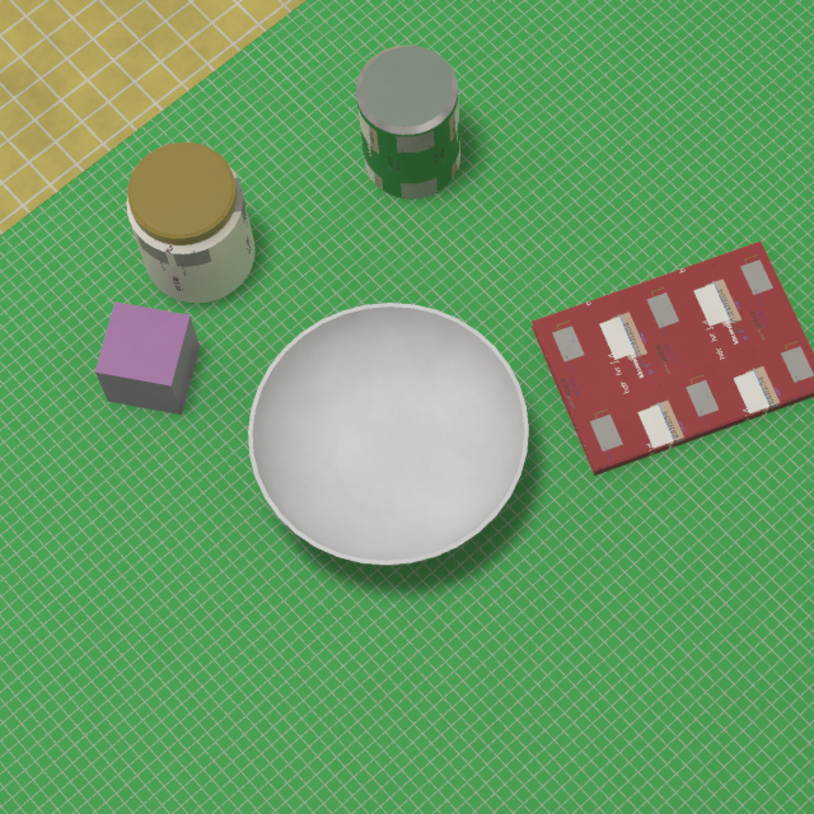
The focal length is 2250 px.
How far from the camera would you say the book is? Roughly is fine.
About 1.7 m.
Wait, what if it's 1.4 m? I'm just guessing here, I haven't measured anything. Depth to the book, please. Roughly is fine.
It's about 1.7 m away.
